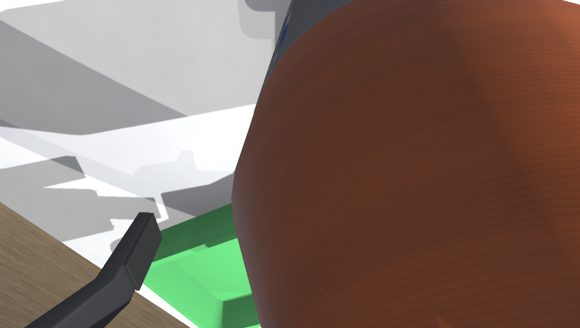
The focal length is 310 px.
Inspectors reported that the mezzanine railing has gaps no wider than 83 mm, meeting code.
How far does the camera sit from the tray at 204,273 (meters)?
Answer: Its depth is about 0.235 m.
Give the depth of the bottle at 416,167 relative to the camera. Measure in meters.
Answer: I'd say 0.019 m.
